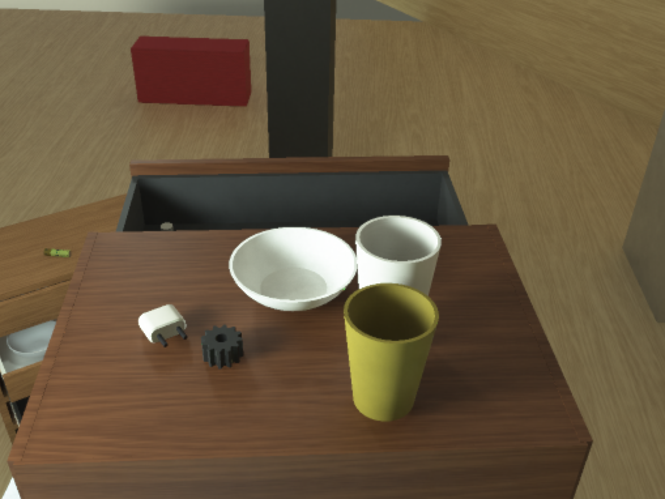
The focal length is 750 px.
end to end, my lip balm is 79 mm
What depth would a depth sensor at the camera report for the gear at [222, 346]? roughly 641 mm
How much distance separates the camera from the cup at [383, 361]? roughly 553 mm
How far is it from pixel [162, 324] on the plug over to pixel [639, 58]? roughly 3690 mm
